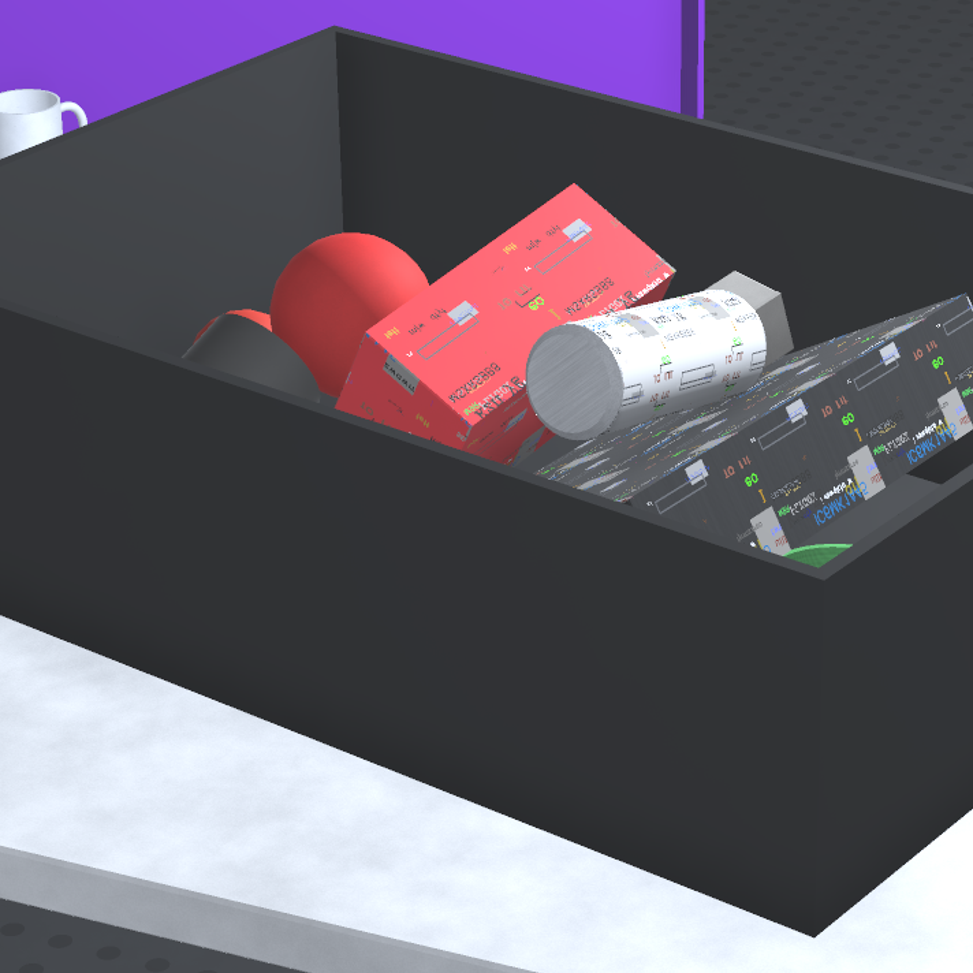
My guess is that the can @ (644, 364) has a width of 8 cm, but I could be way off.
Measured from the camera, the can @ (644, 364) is 158 cm away.
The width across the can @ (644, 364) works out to 5 cm.
